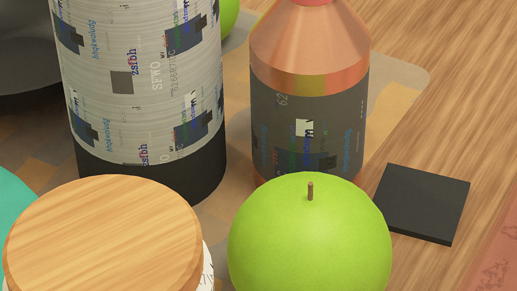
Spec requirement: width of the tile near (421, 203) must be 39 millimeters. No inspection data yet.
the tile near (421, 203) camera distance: 565 millimeters.
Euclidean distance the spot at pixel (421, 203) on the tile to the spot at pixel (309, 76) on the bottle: 113 millimeters.
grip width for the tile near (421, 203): 48 millimeters.
